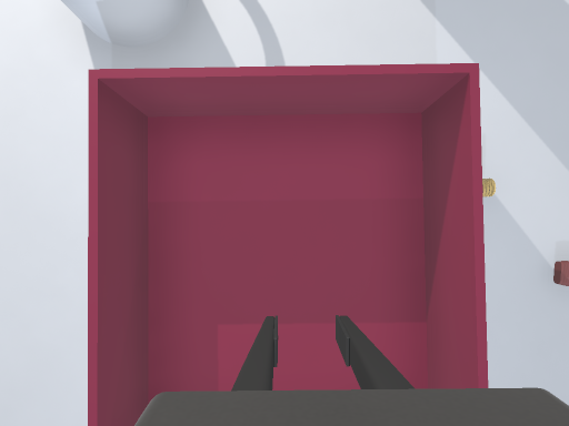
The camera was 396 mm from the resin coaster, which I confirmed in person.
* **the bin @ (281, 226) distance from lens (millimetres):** 290
